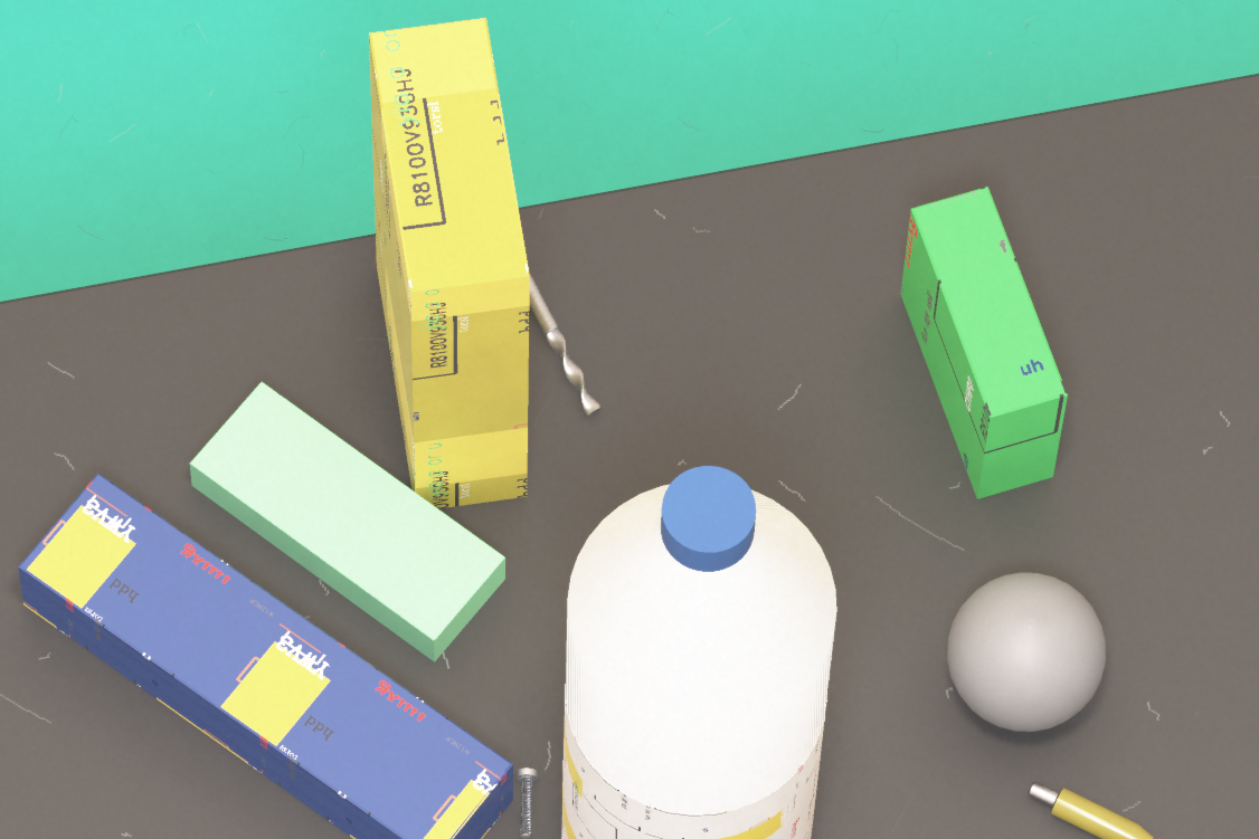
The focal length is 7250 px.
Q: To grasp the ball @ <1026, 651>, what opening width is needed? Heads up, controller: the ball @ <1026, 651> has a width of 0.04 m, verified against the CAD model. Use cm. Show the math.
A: True size: about 4.0 cm (from the question)
There's nothing to calculate: the width is 4.0 cm.
